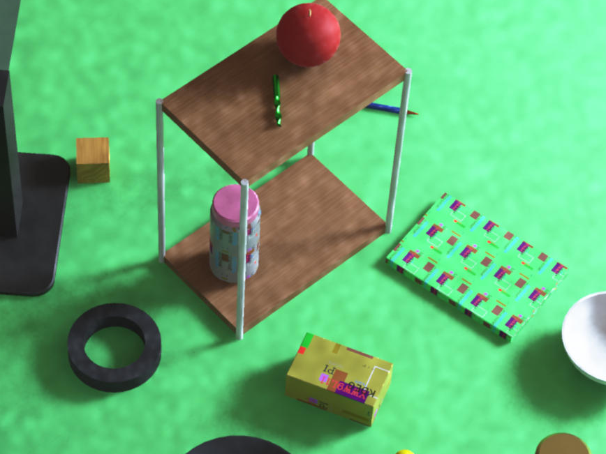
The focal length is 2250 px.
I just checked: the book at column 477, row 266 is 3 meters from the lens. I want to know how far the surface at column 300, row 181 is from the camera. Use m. Roughly 3.07 meters
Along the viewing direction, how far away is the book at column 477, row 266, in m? 3 meters
